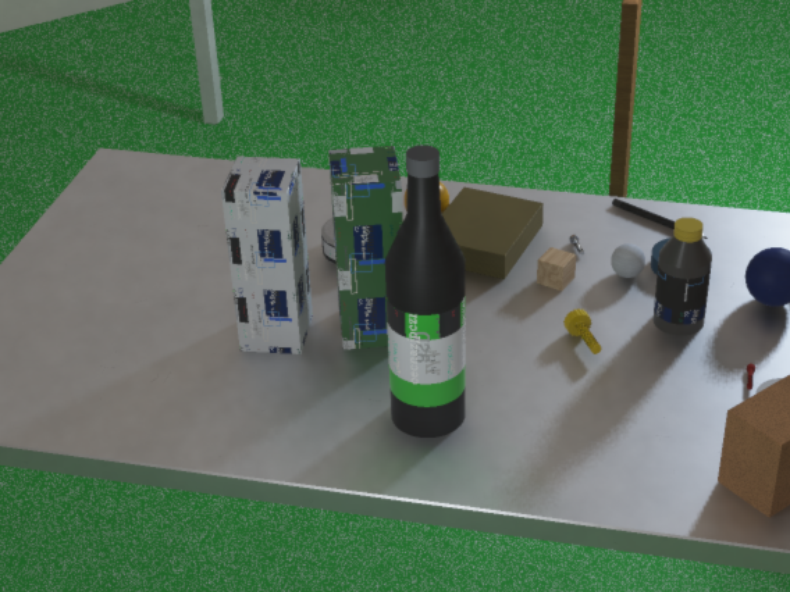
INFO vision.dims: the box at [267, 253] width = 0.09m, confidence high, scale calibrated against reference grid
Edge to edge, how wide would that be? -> 0.09m
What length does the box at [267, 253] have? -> 0.22m
